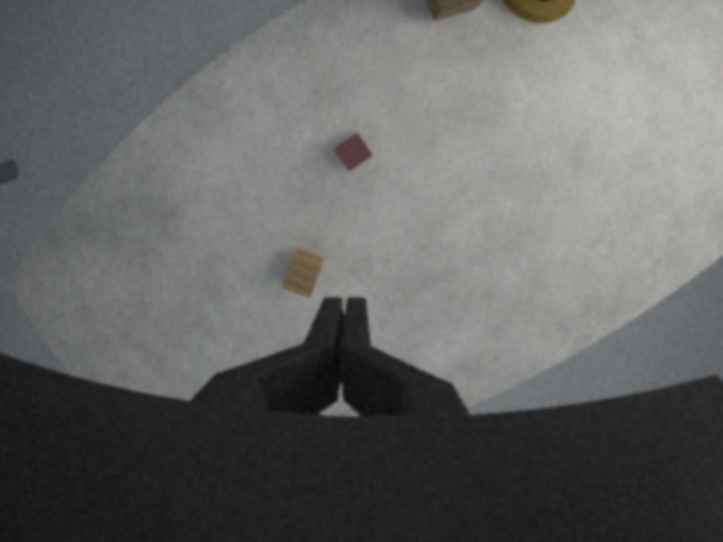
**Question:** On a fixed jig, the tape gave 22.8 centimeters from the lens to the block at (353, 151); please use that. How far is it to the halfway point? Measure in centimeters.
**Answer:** 11.4 centimeters

